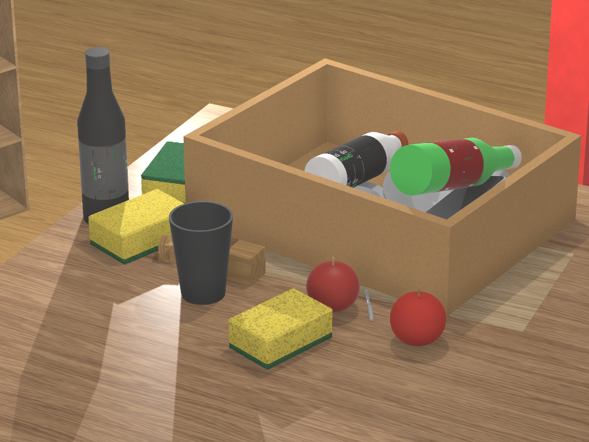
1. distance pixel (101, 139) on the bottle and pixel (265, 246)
Around 0.24 m.
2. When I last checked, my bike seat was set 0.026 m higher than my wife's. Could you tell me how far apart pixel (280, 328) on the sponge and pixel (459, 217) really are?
Around 0.25 m, point to point.
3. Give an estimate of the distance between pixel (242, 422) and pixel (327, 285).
Roughly 0.24 m.
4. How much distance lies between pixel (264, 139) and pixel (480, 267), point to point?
roughly 0.39 m
